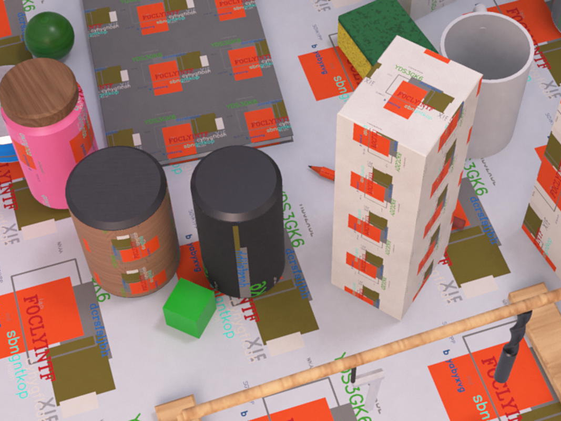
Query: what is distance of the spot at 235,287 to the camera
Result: 86 cm
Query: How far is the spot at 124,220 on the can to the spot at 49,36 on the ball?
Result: 26.5 cm
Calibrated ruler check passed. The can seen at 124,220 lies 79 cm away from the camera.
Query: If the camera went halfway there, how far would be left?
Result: 39.5 cm
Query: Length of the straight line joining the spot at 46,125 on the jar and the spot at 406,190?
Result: 28.4 cm
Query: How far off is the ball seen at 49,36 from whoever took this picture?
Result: 97.9 cm
